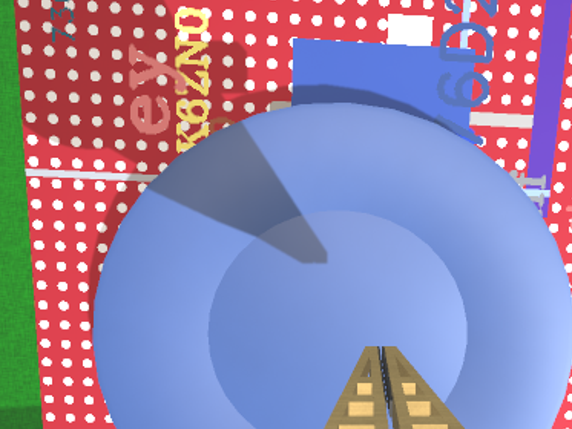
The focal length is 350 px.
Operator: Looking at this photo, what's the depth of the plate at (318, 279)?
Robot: 182 millimetres.
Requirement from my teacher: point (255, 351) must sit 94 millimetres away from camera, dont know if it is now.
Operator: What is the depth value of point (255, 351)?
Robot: 193 millimetres.
